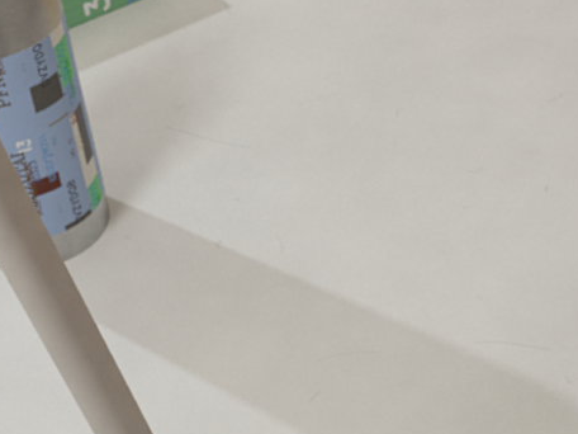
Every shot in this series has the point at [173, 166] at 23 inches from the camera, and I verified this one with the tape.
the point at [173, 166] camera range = 23 inches.
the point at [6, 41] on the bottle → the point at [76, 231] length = 3 inches.
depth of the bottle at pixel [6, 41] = 19 inches.
